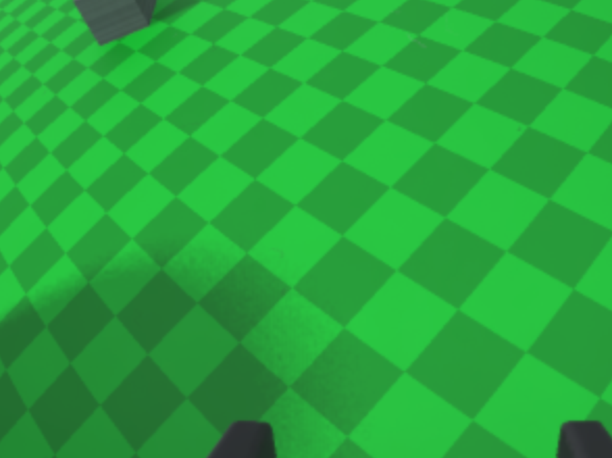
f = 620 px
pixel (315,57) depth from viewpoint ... 0.194 m
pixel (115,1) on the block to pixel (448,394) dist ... 0.205 m
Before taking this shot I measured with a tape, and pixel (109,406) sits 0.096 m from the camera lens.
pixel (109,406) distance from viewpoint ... 0.096 m
